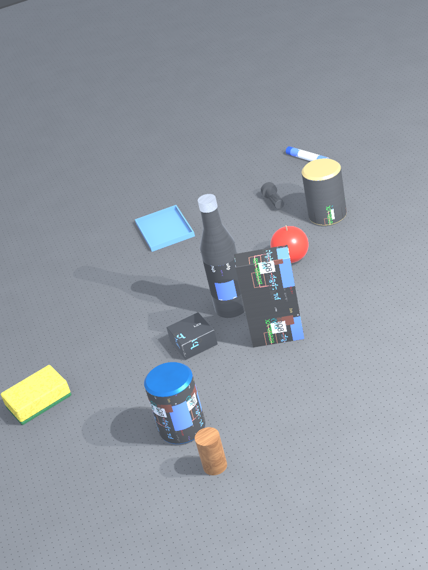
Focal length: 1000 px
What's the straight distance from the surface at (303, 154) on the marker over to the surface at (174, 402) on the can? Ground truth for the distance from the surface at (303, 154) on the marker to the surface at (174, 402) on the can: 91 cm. 91 cm
